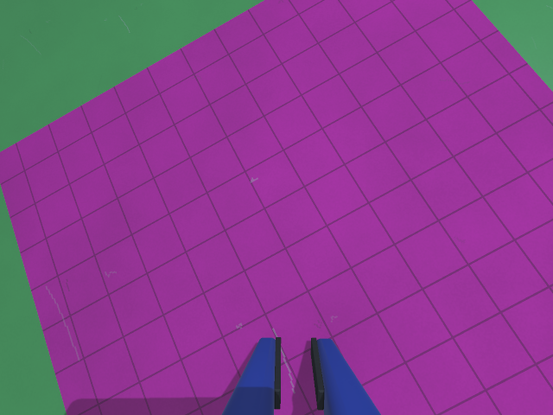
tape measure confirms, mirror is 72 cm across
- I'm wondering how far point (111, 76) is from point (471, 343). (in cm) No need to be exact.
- 19 cm.
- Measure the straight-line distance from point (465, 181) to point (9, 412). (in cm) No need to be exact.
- 20 cm.
